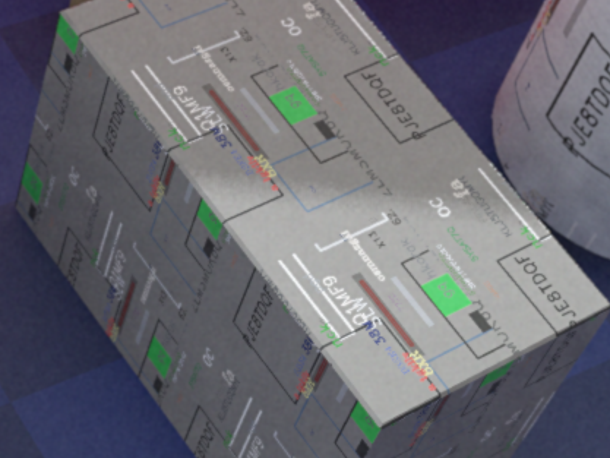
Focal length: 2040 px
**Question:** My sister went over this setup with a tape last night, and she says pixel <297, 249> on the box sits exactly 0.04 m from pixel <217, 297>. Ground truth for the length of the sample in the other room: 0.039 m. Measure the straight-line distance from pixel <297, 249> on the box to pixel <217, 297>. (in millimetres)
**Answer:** 40 millimetres

